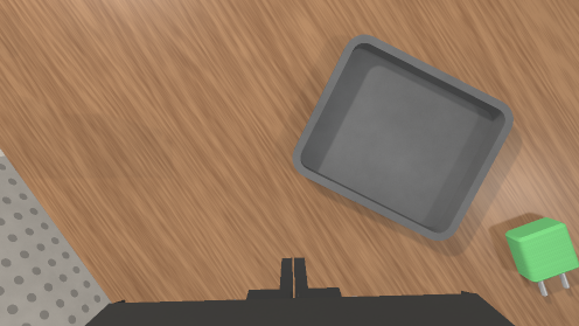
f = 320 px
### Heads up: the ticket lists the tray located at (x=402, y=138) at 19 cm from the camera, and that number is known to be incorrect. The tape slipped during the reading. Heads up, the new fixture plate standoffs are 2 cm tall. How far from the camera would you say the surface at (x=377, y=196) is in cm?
Looks like 27.6 cm.

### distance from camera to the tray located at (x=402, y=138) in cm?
About 27 cm.

